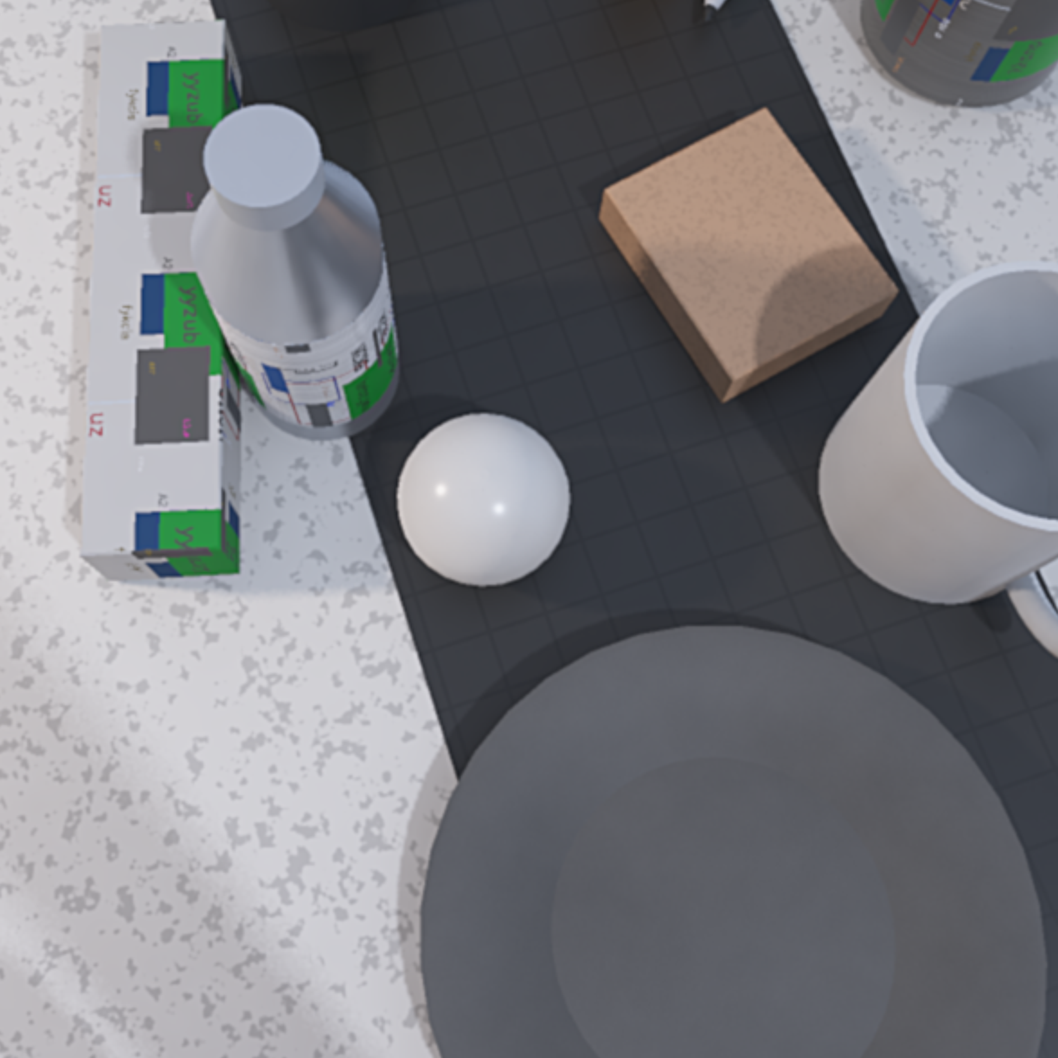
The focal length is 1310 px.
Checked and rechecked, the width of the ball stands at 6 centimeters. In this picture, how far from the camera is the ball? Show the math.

Physical span ≈ 6.0 cm (your figure)
Edge pixels: (398, 499), (569, 499)
Apparent span = 569 − 398 = 171 px
Distance from the camera = focal length × physical span / apparent span = 1310 × 6.0 / 171 = 46.0 cm
